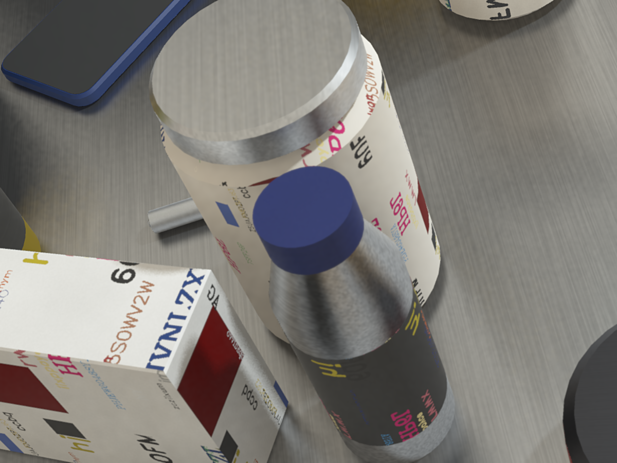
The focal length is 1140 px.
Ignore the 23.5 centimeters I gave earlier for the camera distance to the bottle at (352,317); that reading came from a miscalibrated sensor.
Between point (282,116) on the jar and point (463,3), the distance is 20.3 centimeters.
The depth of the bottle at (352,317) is 33.7 centimeters.
